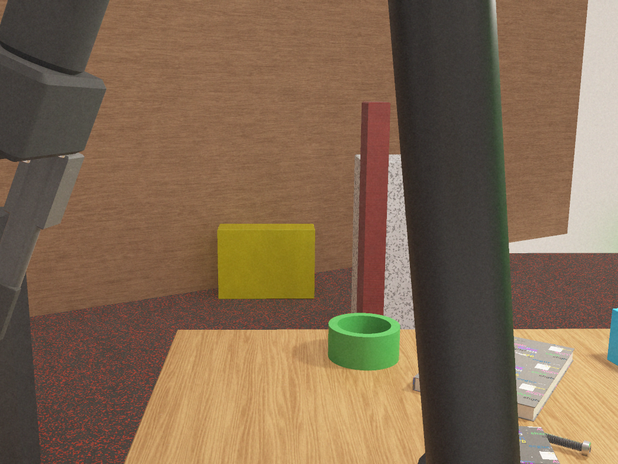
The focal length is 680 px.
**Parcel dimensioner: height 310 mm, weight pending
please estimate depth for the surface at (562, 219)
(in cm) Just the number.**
614.1

